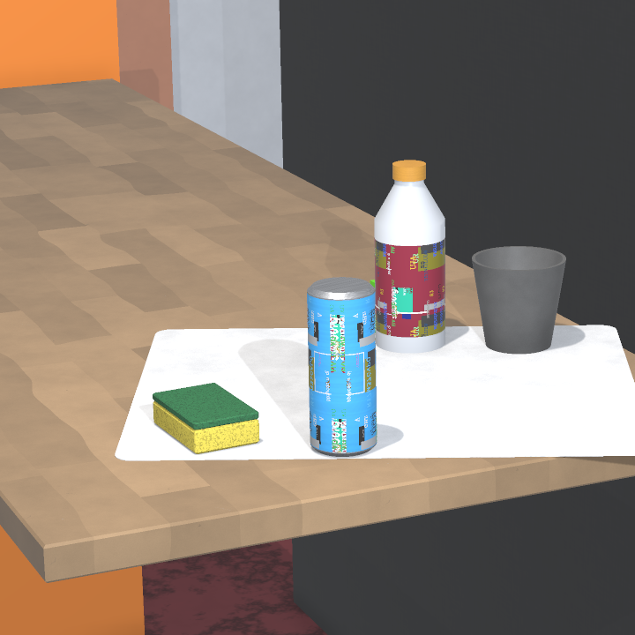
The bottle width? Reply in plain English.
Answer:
Roughly 0.06 m.
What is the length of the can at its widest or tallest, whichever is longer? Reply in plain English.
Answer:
About 0.14 m.
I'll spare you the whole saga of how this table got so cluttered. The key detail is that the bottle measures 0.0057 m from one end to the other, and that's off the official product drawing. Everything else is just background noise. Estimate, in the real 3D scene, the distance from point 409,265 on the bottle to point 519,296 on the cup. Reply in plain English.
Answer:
Somewhere around 0.1 m.
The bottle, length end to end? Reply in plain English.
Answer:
Roughly 0.17 m. The 0.0057 m figure must have the wrong number or unit.
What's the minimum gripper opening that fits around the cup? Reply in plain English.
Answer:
It's about 0.07 m across.
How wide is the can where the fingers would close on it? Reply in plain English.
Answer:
My estimate is 0.05 m.
